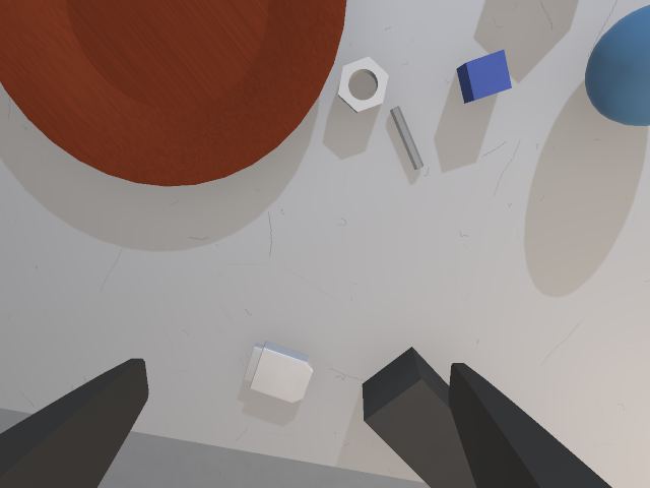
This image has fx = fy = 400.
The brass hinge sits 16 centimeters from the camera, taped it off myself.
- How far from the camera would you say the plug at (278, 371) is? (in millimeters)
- 274 millimetres
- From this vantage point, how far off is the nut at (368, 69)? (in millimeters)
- 221 millimetres
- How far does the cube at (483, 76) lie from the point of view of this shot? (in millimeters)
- 212 millimetres
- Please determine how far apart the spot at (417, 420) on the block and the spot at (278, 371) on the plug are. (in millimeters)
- 95 millimetres
